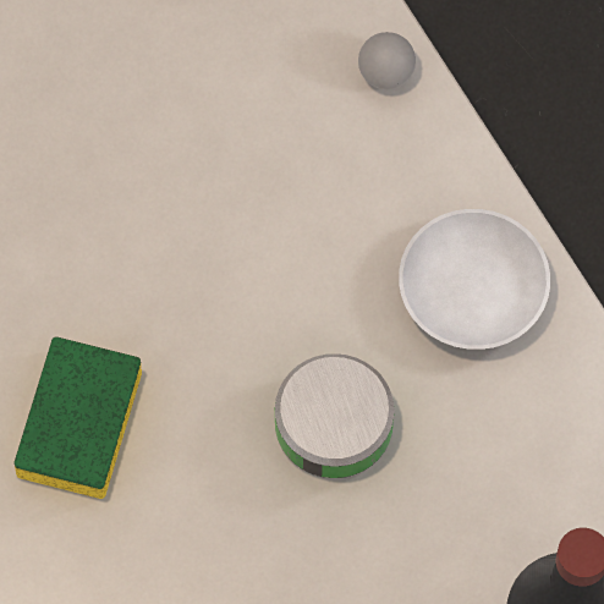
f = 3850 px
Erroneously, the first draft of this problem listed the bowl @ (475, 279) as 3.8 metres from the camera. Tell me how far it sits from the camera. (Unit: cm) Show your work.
Real size ~ 10.9 cm
Edge pixels: (399, 279), (549, 279)
Apparent size = 549 - 399 = 150 px
Distance = focal length * real size / apparent size = 3850 * 10.9 / 150 = 279.8 cm
